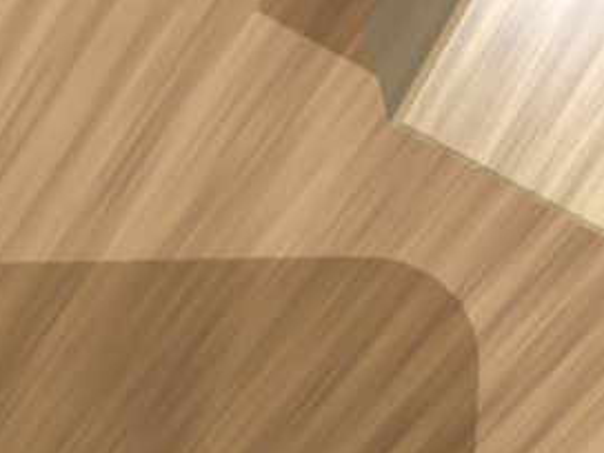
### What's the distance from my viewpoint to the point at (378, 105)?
around 16.2 cm

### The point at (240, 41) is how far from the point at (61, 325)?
around 6 cm

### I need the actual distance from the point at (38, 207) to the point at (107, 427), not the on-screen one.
around 4.3 cm

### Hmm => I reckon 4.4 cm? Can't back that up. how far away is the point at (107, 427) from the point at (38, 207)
around 4.3 cm

